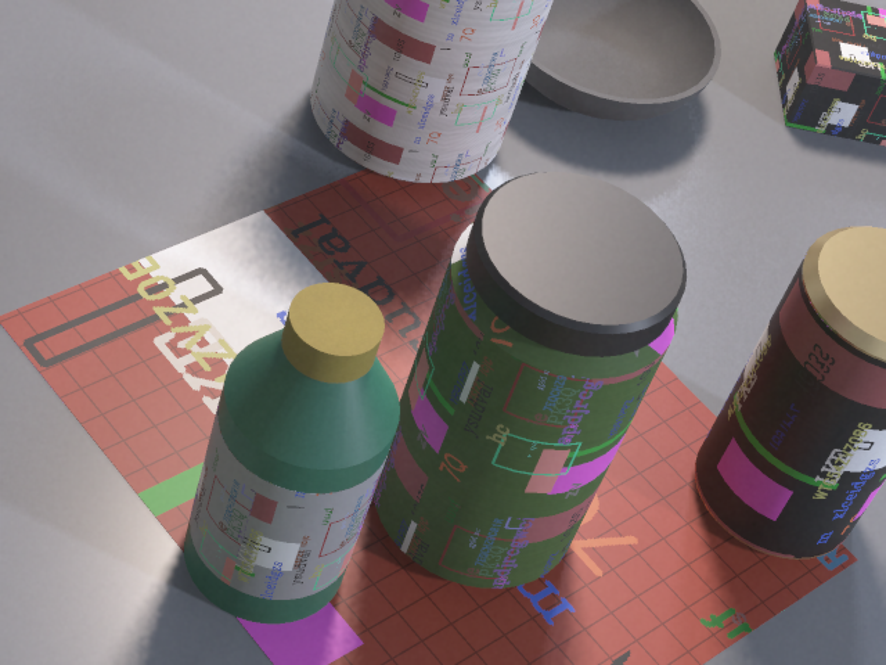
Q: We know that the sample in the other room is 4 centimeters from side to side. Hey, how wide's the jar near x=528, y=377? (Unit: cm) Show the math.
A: Depth ≈ 65.9 cm
Endpoints: (426, 332), (627, 429)
Size in pixels = √((627 - 426)² + (429 - 332)²) = 223 px
Focal length ≈ 1980 px
True size = depth × size in pixels / focal length = 65.9 × 223 / 1980 = 7.4 cm
